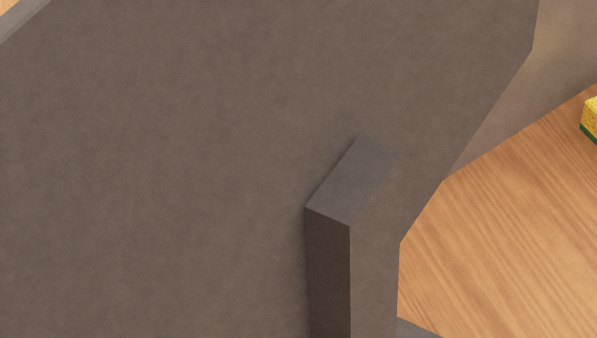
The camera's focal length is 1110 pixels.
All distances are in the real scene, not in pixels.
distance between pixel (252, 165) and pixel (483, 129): 0.47 meters.
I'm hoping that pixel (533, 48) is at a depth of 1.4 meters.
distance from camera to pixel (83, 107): 0.35 meters.
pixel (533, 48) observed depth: 0.88 meters.
